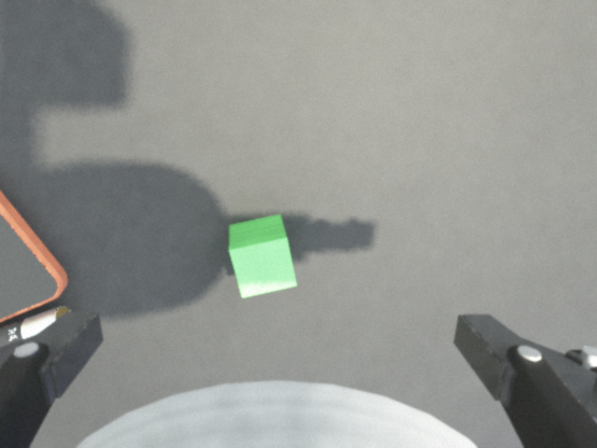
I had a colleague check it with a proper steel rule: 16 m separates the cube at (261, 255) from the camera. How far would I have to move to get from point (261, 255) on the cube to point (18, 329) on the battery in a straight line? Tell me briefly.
~12.6 cm

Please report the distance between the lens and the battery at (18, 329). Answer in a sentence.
The depth is 17.5 cm.

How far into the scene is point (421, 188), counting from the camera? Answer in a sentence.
I'd say 19 cm.

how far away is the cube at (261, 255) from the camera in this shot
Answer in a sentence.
That 16 m doesn't fit this picture. I'd estimate 16.3 cm.

